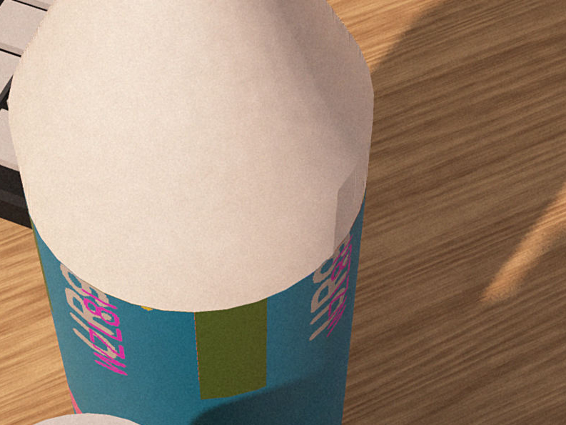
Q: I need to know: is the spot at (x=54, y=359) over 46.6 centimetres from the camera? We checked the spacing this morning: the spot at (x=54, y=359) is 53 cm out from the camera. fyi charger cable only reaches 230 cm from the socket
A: Yes
